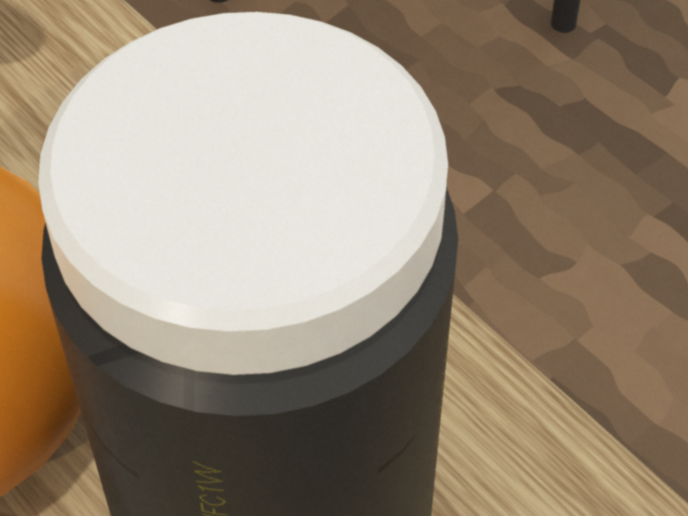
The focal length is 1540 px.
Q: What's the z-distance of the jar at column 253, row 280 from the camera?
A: 20.5 cm.
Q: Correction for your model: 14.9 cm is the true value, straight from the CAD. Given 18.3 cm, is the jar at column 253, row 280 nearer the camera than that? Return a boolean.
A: True
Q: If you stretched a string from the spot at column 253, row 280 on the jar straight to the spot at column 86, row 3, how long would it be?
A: 16.6 cm.
